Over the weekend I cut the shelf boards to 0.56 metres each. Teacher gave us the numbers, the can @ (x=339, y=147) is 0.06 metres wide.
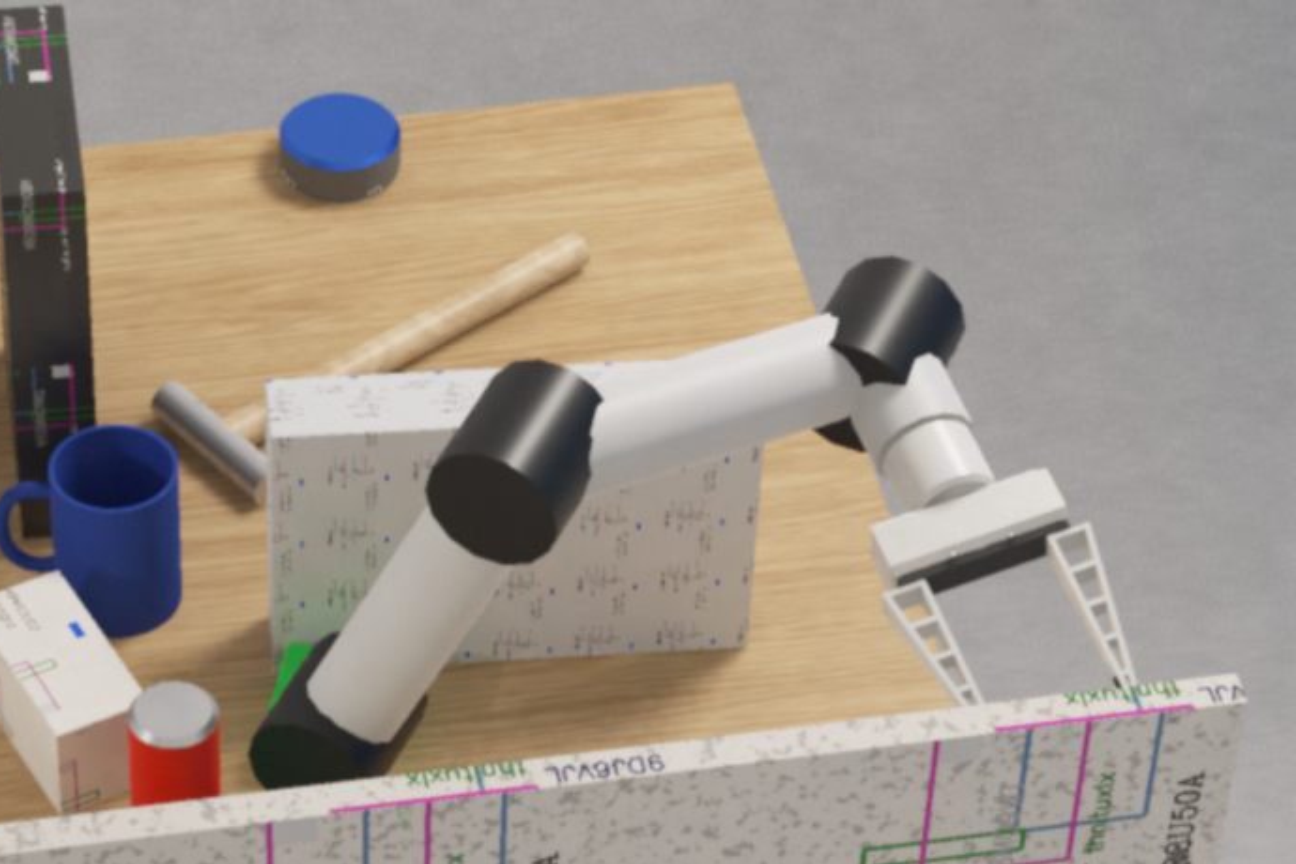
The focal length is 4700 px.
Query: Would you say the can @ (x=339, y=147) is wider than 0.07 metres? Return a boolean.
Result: false
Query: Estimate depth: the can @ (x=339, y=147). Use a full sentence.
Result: The can @ (x=339, y=147) sits 2.34 metres from the camera.
